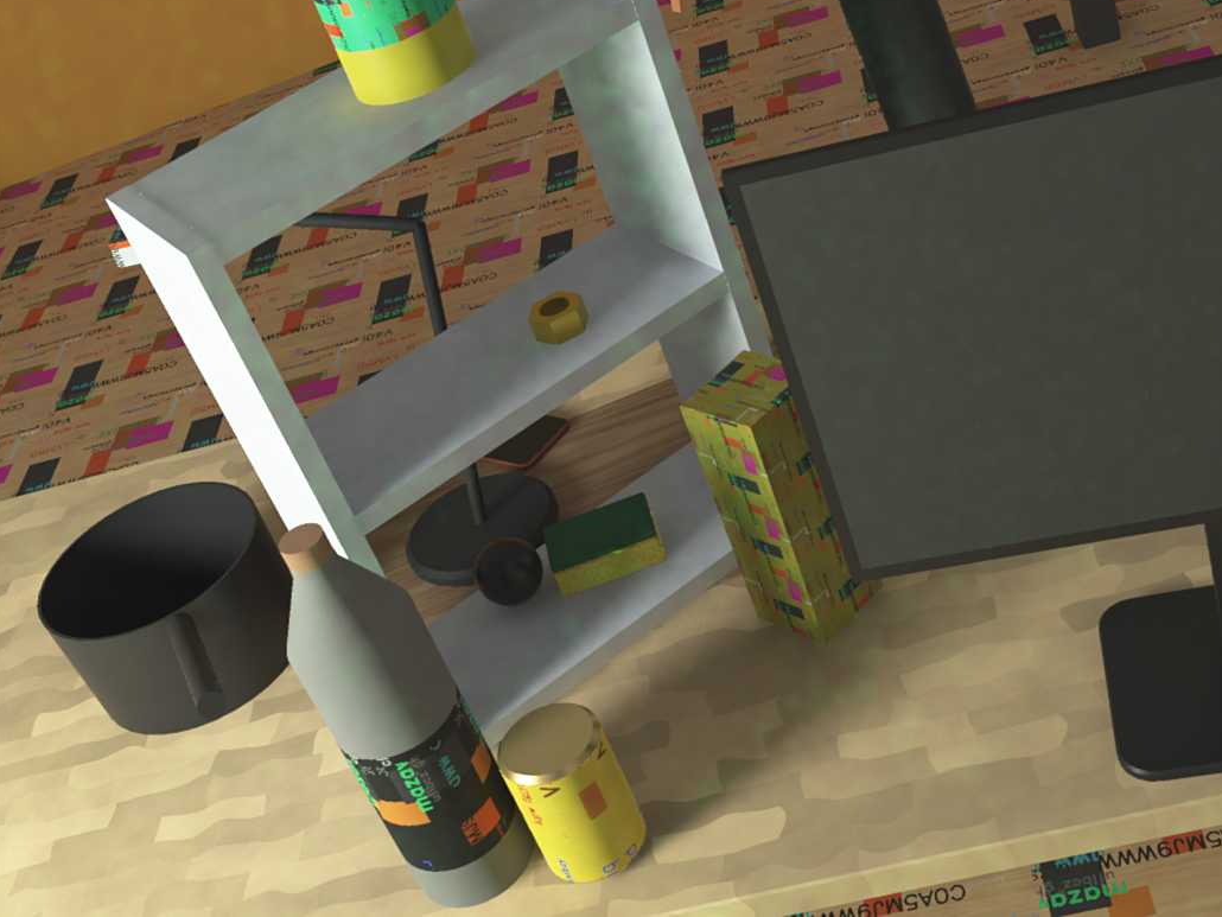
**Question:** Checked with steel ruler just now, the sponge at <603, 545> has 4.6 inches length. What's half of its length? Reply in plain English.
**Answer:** That comes to 2.3 inches.

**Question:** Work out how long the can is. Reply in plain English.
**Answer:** 6.4 inches.

